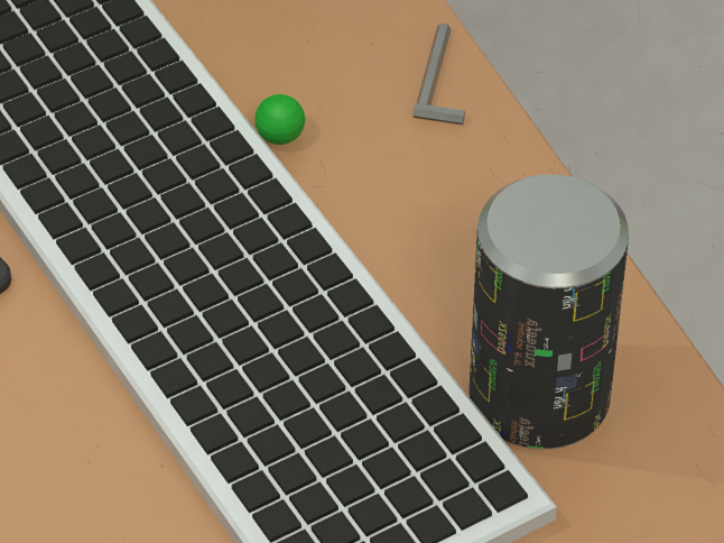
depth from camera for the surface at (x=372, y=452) 4.3 feet.
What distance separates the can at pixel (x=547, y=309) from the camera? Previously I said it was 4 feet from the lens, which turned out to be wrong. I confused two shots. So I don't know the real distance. 4.1 feet.
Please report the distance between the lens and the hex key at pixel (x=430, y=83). 4.8 feet.
